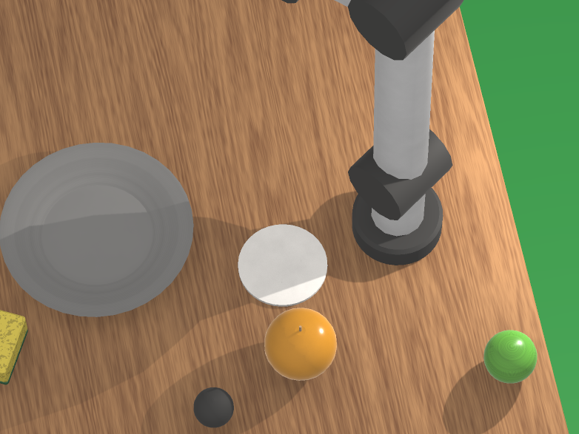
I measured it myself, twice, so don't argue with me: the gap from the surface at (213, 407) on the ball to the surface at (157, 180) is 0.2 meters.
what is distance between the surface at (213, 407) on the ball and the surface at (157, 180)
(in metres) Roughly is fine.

0.2

